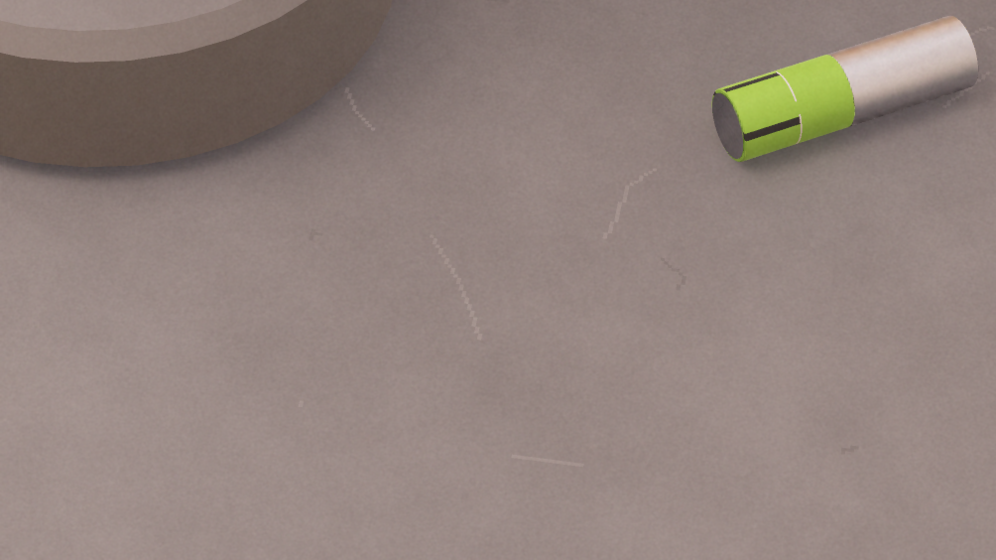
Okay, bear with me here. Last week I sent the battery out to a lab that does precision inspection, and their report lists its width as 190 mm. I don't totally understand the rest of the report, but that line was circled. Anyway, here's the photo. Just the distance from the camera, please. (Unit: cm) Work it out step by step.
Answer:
190 mm can't be right, so I'll go by the picture.
True size: about 1.4 cm
Opposite edges: (834, 52), (856, 123)
Apparent size = sqrt((856 - 834)^2 + (123 - 52)^2) = 74 px
Focal length: about 3960 px
Depth = focal length * true size / apparent size = 3960 * 1.4 / 74 = 74.9 cm
